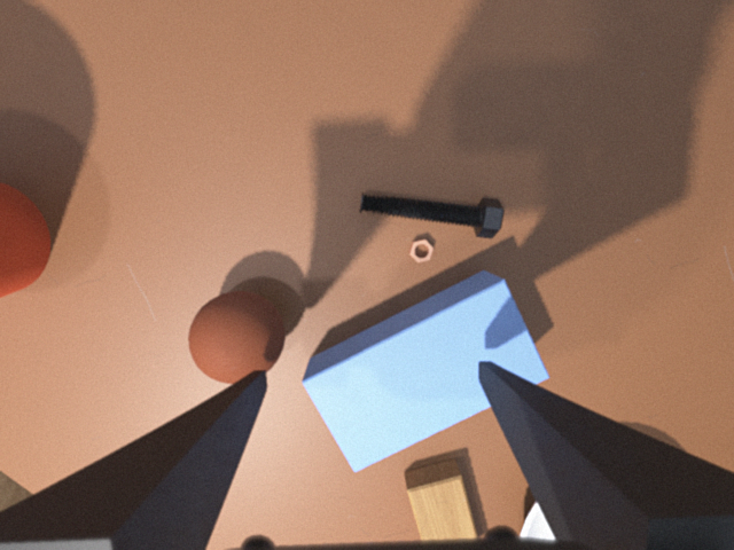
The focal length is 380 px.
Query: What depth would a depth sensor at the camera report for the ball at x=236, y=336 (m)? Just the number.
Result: 0.148
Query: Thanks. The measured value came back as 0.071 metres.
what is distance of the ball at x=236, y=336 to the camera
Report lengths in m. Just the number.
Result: 0.071
